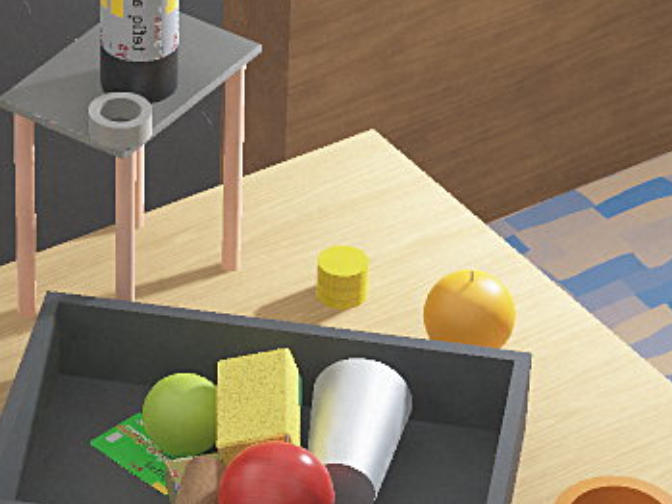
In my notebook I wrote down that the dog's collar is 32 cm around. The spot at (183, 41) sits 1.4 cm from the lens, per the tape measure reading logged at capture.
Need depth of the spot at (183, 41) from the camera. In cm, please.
Roughly 290 cm. The 1.4 cm figure must have the wrong number or unit.
